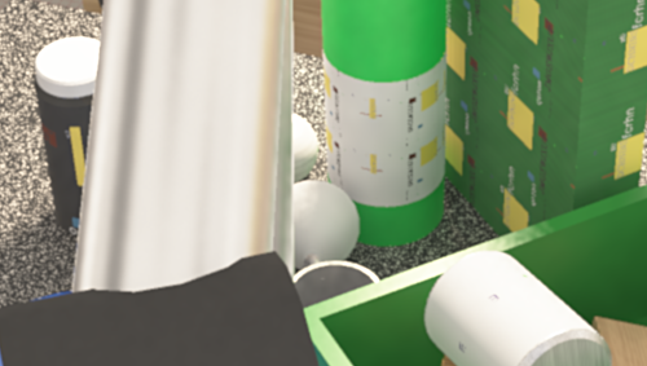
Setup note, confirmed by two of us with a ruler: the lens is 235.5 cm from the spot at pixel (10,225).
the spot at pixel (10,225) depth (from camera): 235.5 cm
